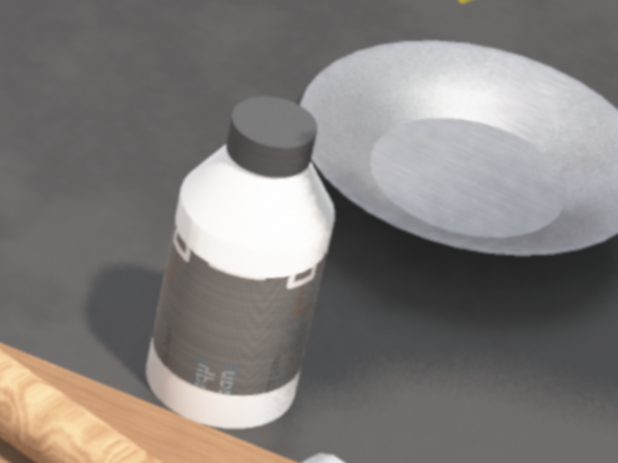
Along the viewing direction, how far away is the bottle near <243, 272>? The camera is 1.38 m from the bottle near <243, 272>.
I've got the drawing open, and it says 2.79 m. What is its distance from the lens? No need to estimate: it's 2.79 m.
